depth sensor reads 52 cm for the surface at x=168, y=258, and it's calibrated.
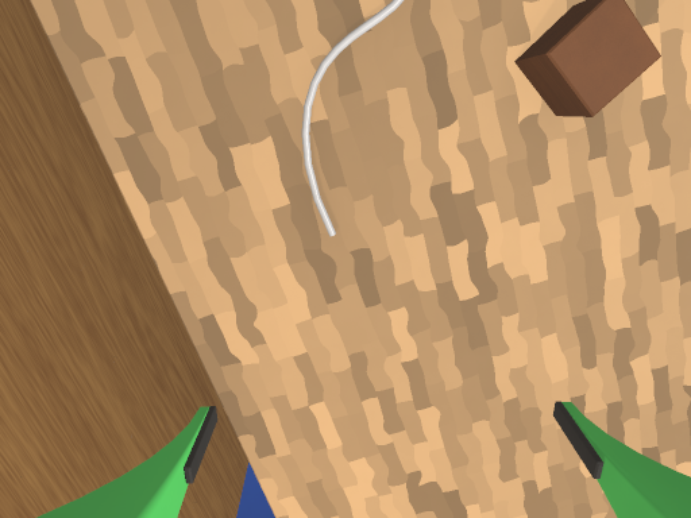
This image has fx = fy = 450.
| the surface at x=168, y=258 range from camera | 52 cm |
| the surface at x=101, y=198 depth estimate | 111 cm |
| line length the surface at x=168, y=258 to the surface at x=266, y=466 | 32 cm |
